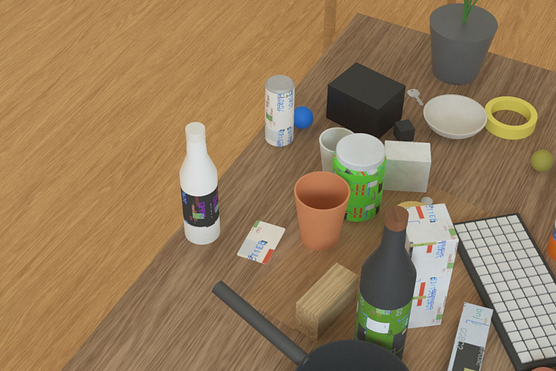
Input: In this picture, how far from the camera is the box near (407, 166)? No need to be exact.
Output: 160 cm
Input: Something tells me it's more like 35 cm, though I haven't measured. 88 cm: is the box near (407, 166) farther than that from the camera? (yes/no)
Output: Yes
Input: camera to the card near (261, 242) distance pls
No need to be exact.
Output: 156 cm
